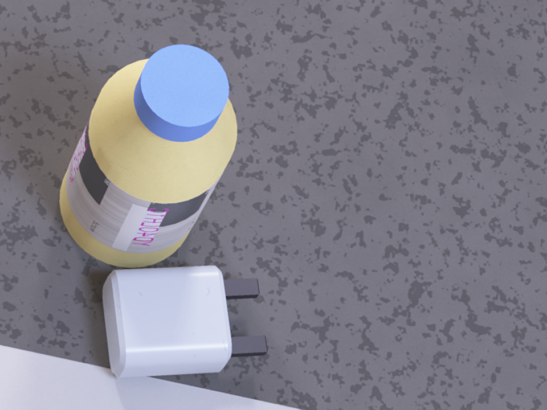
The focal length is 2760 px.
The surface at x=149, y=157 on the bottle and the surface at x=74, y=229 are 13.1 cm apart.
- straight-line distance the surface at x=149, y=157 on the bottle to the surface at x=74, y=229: 13.1 cm
